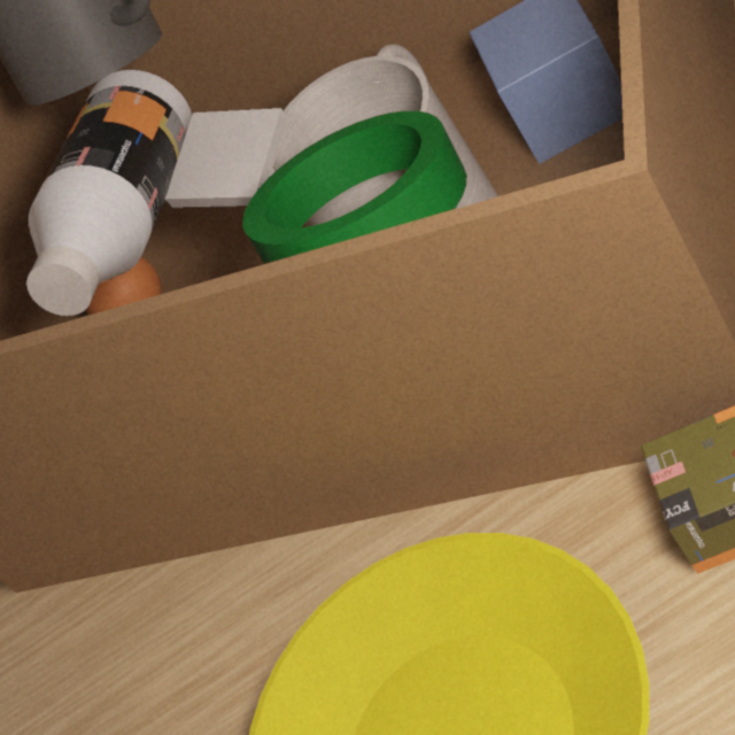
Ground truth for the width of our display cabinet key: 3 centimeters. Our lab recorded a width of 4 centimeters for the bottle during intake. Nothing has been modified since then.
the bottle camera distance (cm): 55.1
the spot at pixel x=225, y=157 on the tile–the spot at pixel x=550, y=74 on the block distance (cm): 12.1
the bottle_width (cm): 4
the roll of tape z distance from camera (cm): 54.7
